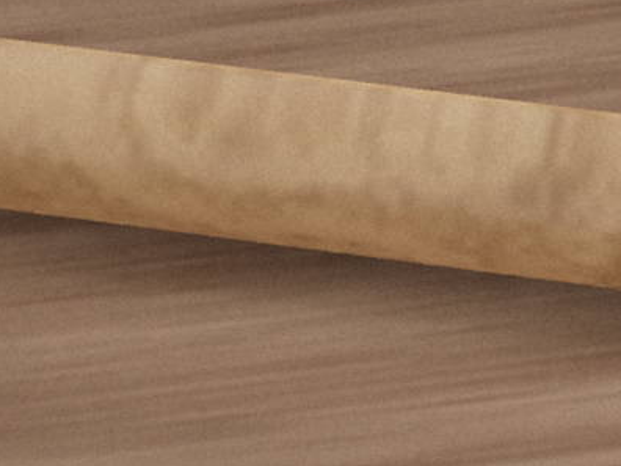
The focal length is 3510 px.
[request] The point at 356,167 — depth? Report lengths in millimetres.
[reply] 497
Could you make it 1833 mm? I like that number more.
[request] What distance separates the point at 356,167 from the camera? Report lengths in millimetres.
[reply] 497
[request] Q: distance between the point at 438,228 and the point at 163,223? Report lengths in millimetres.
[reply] 41
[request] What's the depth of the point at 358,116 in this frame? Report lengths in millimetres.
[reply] 499
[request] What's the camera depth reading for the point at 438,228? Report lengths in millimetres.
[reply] 497
